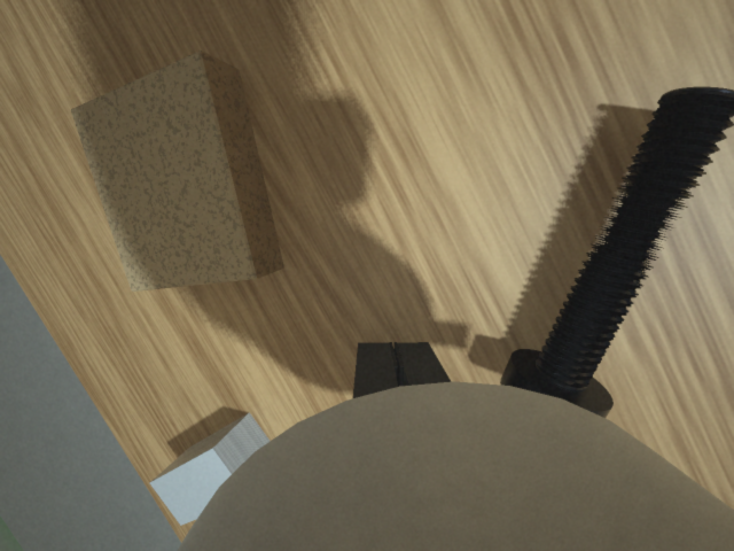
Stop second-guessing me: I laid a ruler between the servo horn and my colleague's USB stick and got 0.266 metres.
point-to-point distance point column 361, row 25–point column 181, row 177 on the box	0.088 metres.
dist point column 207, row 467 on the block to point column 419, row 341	0.126 metres.
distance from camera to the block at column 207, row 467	0.159 metres.
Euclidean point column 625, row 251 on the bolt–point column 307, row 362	0.131 metres.
